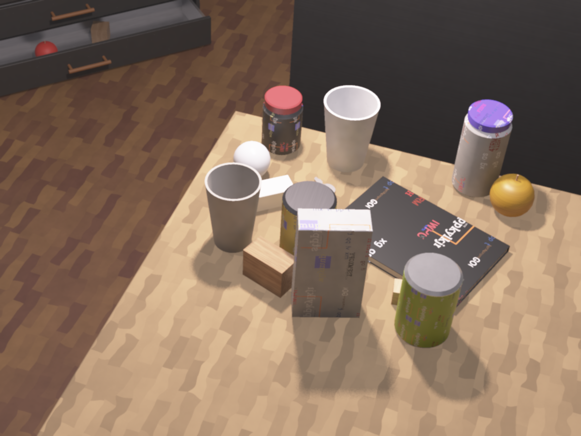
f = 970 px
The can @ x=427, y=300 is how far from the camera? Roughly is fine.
120 centimeters
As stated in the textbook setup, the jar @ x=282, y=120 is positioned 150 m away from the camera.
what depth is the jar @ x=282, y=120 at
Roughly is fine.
150 m can't be right. It looks like about 147 centimeters.
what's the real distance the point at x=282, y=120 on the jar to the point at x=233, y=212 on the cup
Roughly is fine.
23 centimeters
